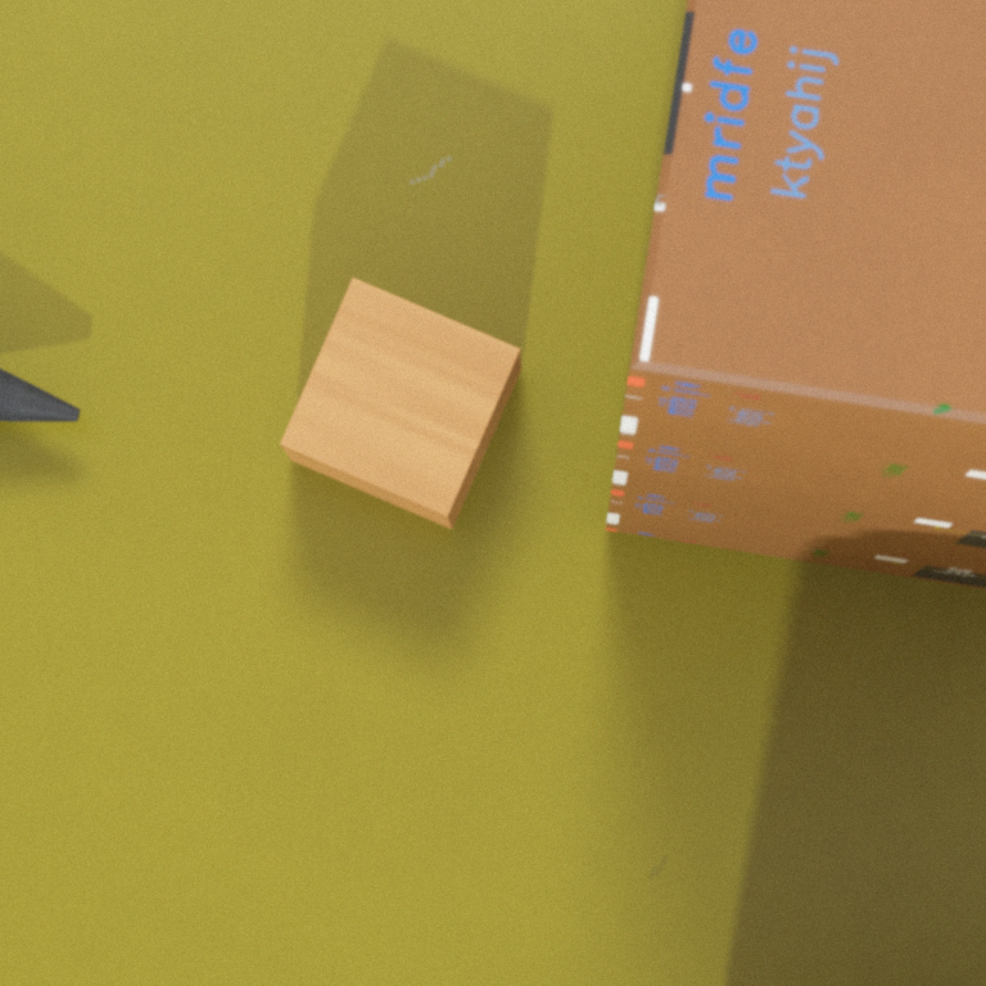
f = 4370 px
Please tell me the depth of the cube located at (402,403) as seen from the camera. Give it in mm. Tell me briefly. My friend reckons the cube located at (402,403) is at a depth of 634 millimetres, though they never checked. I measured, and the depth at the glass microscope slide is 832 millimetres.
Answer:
Close to 560 mm.
